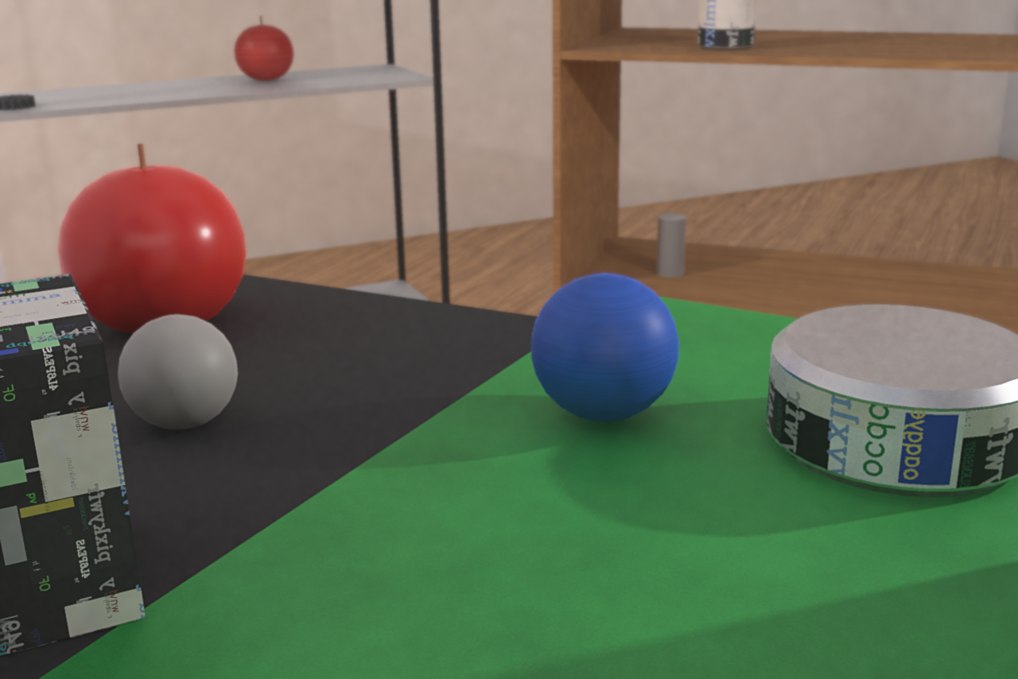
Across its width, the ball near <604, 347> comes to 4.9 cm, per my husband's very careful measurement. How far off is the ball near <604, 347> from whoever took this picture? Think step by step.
Real span ≈ 4.9 cm (as stated)
Edge pixels: (531, 347), (678, 347)
Apparent span = 678 − 531 = 147 px
Focal length ≈ 1150 px
Distance = focal length × real span ÷ apparent span = 1150 × 4.9 ÷ 147 = 38.3 cm
